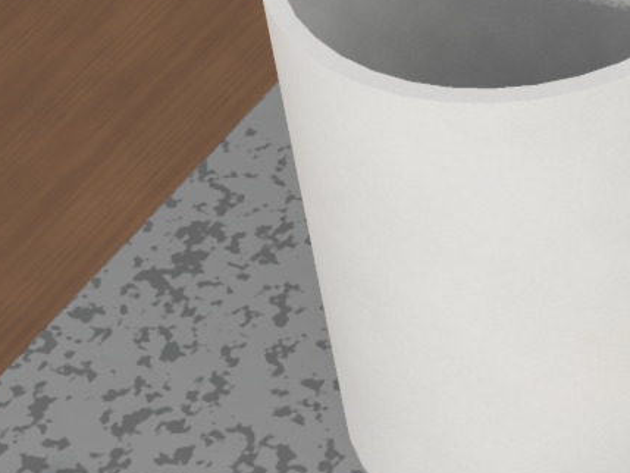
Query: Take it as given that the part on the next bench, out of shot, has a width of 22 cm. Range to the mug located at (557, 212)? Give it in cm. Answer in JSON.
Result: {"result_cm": 43.4}
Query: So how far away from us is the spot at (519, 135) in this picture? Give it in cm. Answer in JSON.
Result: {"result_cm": 42.4}
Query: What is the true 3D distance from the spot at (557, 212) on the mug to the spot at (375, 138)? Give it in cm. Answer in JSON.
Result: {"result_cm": 2.7}
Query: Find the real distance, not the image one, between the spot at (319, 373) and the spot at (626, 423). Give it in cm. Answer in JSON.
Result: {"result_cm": 7.1}
